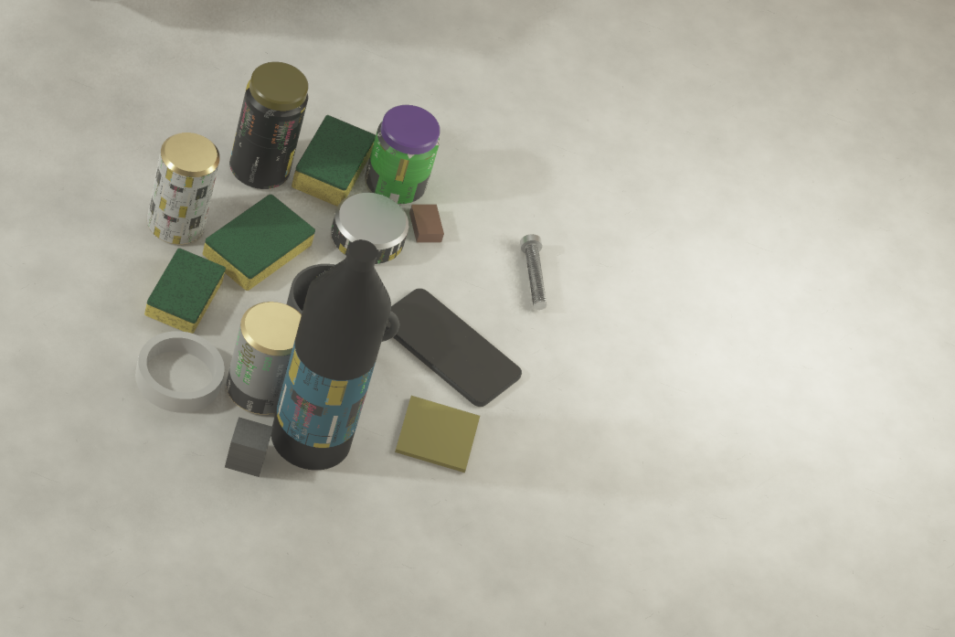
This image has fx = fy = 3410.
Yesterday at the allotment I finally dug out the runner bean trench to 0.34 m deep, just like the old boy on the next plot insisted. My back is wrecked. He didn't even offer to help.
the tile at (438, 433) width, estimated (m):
0.08
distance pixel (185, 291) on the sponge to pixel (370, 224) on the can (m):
0.24
